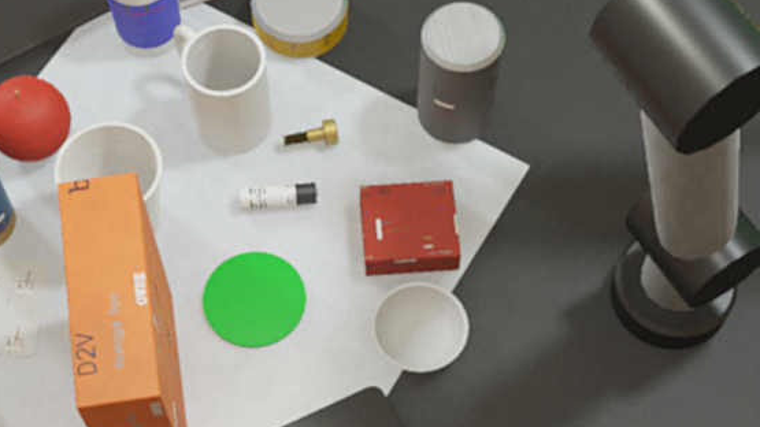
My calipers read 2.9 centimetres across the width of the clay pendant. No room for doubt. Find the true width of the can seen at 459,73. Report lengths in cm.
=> 6 centimetres
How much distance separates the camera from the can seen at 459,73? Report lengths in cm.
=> 114 centimetres
